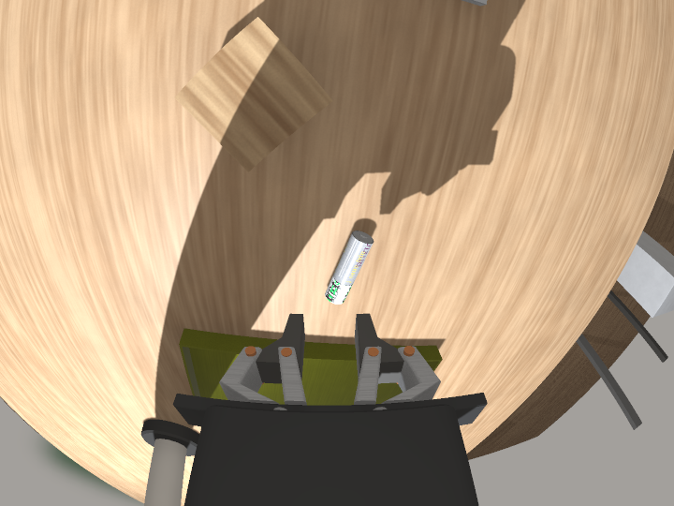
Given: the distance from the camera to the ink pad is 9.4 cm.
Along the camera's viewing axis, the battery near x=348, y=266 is 18.4 cm out.
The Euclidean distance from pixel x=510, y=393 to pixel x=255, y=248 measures 41.8 cm.
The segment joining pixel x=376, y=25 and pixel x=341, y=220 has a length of 11.4 cm.
